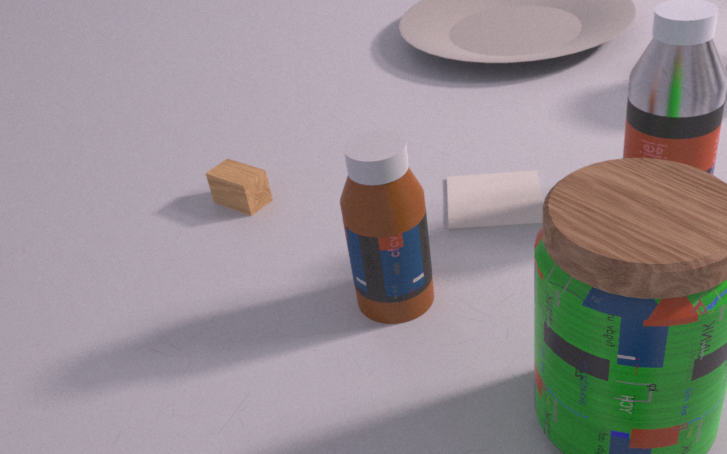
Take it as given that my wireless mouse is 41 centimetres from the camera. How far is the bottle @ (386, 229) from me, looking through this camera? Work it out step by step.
True size ≈ 10.3 cm
Edge pixels: (370, 130), (402, 322)
Size in the image = sqrt((402 - 370)^2 + (322 - 130)^2) = 195 px
Focal length ≈ 760 px
Depth = focal length * true size / size in the image = 760 * 10.3 / 195 = 40.1 cm
